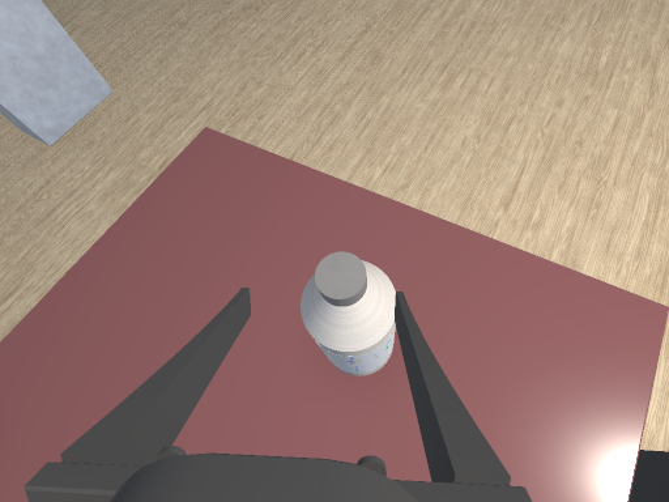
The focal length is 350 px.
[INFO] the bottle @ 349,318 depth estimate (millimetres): 213
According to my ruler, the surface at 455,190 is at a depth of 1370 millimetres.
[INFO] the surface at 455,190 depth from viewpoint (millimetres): 1370
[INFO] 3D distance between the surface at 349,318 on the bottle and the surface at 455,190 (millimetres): 1265
